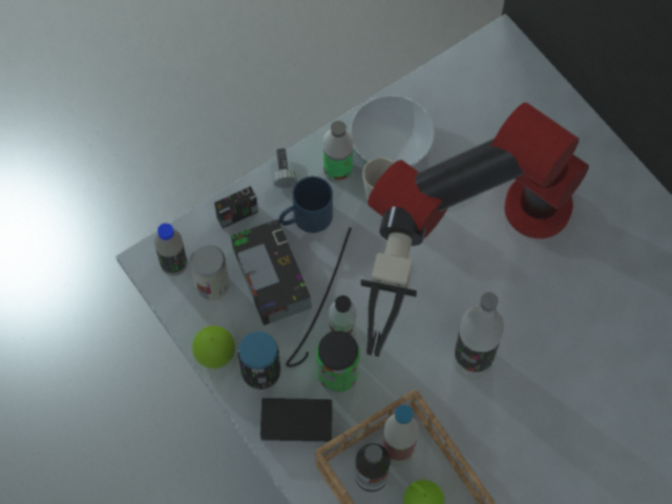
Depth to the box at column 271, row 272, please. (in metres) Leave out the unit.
2.59
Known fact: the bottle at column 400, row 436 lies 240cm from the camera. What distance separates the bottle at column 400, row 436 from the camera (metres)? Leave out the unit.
2.4
